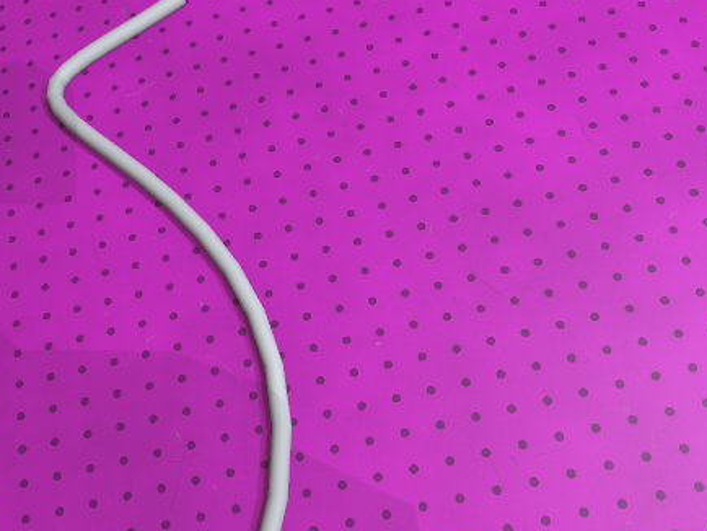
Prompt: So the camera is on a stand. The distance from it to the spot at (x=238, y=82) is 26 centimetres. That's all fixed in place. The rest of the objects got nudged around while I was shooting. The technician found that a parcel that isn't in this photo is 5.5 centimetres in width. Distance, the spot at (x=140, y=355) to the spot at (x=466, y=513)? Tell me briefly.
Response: Straight line: 11.5 centimetres.

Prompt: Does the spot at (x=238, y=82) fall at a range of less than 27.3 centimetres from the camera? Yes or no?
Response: yes

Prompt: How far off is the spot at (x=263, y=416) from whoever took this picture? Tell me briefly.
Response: Depth: 20.9 centimetres.

